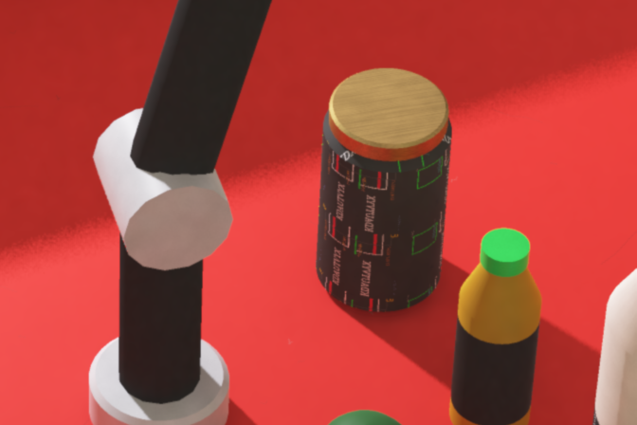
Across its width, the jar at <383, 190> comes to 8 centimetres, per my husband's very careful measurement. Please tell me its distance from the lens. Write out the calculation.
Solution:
Physical size = 8.0 cm (your figure)
Edges: (319, 186), (446, 193)
Apparent size = √((446 - 319)² + (193 - 186)²) = 127 px
Focal length ≈ 4070 px
Depth = focal length × physical size / apparent size = 4070 × 8.0 / 127 = 256.4 cm
